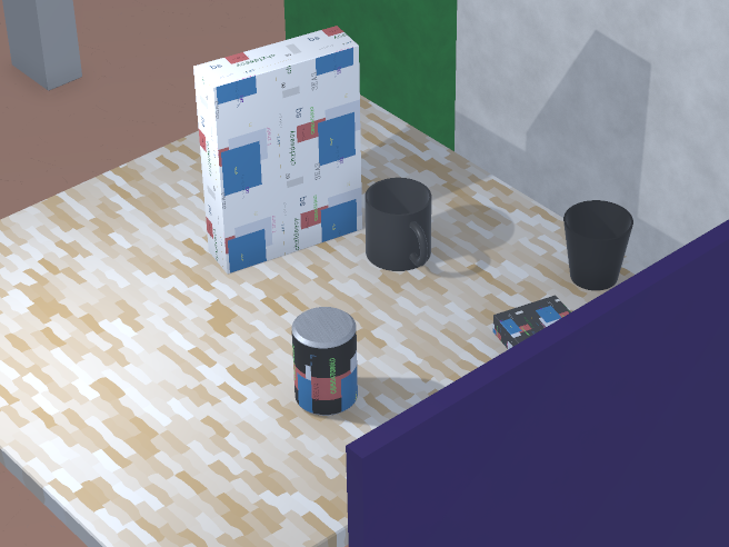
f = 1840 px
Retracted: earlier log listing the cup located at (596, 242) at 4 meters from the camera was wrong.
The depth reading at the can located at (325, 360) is 2.09 meters.
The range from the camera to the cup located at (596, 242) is 2.27 meters.
